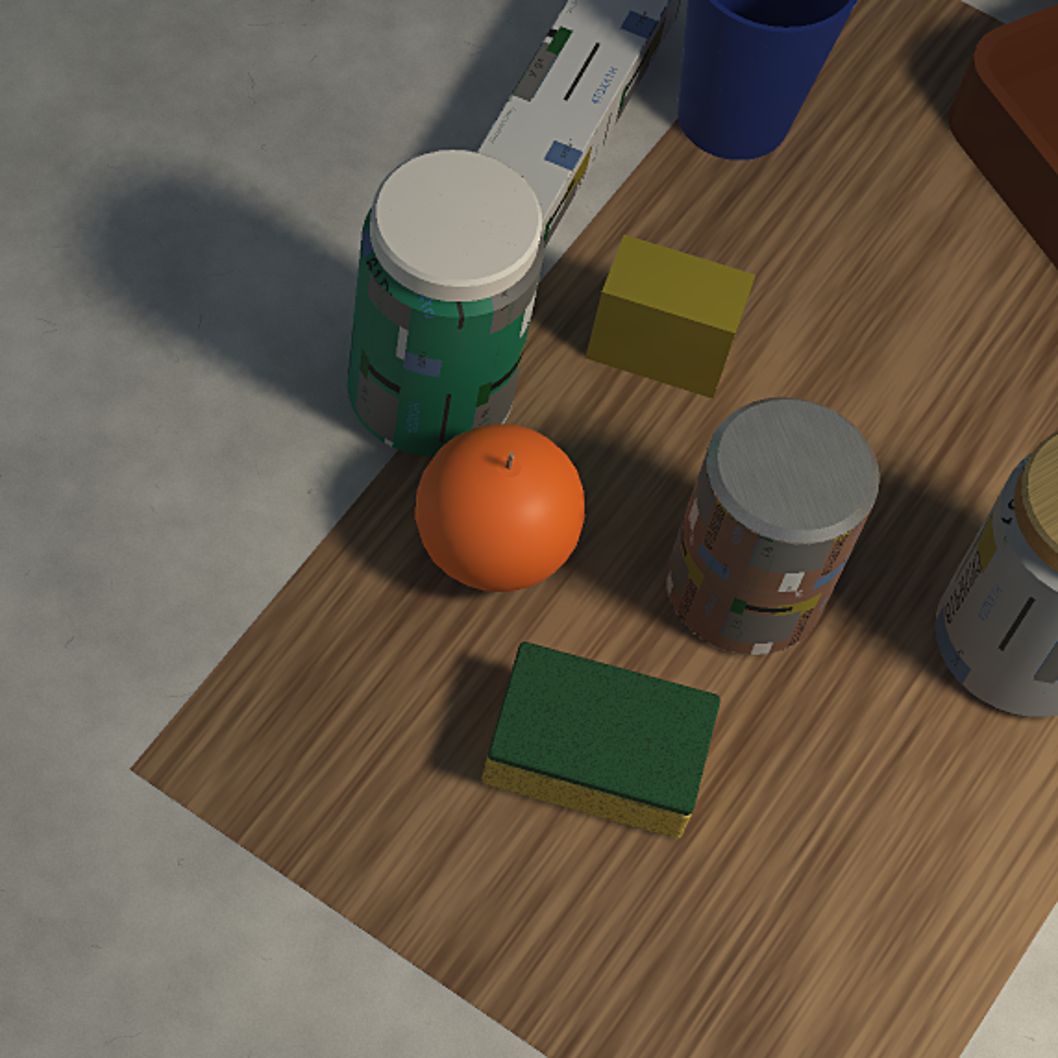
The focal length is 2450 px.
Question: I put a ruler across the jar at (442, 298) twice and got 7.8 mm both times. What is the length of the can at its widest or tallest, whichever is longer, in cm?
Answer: 12.3 centimetres

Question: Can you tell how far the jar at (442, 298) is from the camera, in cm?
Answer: 106.5 centimetres

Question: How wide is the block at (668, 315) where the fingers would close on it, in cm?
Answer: 6.5 centimetres

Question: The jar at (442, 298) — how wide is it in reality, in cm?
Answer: That 7.8 mm doesn't fit this picture. I'd estimate 7.8 centimetres.

